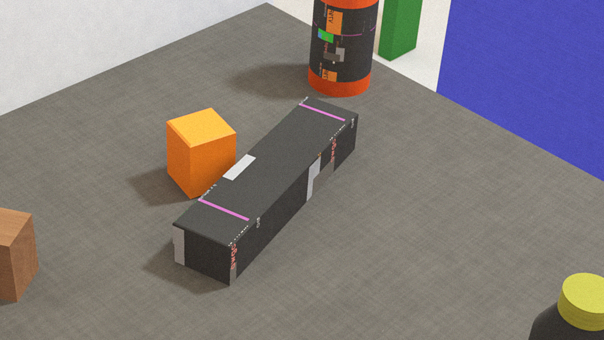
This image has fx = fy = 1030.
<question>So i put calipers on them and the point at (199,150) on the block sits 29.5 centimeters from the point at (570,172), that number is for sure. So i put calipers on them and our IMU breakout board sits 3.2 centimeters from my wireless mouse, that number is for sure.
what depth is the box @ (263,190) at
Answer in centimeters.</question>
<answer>71.4 cm</answer>
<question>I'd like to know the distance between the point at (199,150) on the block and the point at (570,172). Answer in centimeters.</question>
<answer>29.5 cm</answer>
